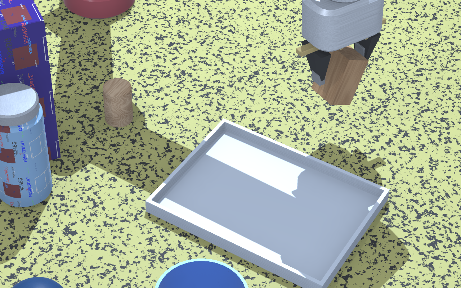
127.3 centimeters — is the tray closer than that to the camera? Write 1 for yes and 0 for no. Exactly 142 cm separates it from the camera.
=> 0
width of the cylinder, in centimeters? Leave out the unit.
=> 4.3
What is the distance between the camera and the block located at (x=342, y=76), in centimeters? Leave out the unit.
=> 142.4
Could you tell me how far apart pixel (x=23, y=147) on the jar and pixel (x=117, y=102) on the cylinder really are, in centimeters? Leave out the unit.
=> 22
